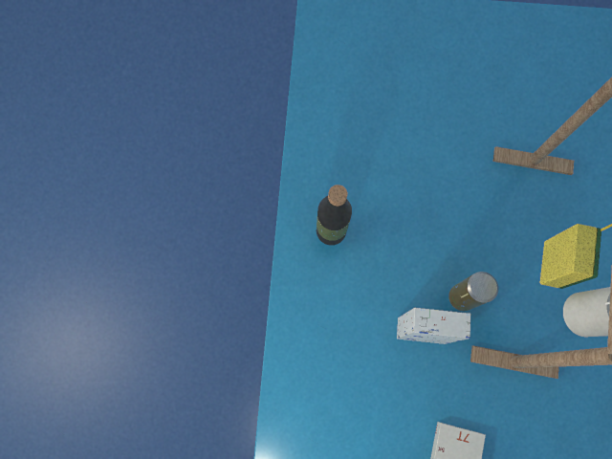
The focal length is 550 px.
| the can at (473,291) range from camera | 93.5cm |
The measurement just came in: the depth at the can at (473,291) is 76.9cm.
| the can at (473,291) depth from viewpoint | 76.9cm |
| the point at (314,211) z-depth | 91.3cm |
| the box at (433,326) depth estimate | 72.9cm |
